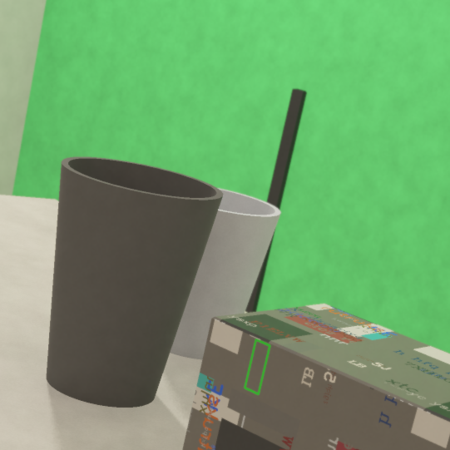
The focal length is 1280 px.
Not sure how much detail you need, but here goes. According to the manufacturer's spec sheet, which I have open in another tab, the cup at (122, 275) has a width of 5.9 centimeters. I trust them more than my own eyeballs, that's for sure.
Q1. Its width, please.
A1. 5.9 centimeters

